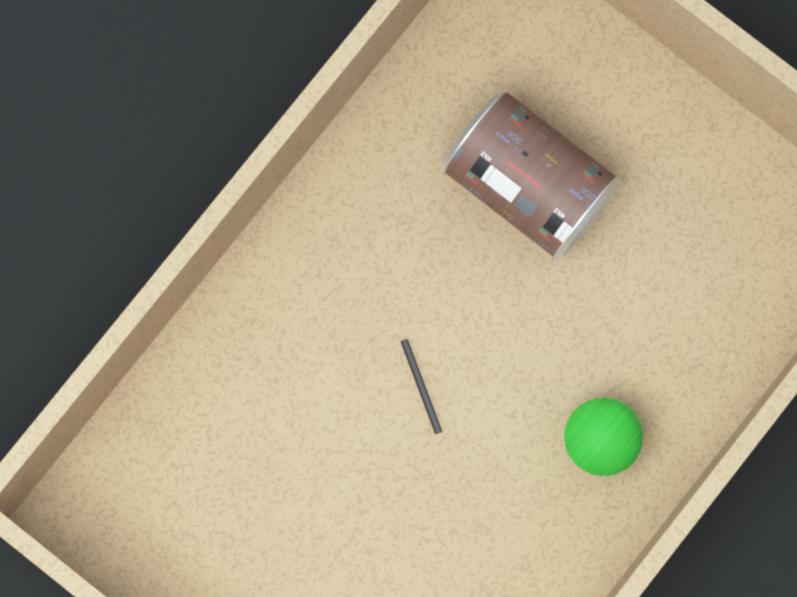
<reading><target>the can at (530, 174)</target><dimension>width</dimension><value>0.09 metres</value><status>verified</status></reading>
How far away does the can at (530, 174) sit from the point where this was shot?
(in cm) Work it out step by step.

Actual size = 9.0 cm (as stated)
Opposite edges: (498, 214), (561, 133)
Size in the image = √((561 − 498)² + (214 − 133)²) = 103 px
Focal length ≈ 2870 px
Distance = focal length × actual size / size in the image = 2870 × 9.0 / 103 = 250.8 cm
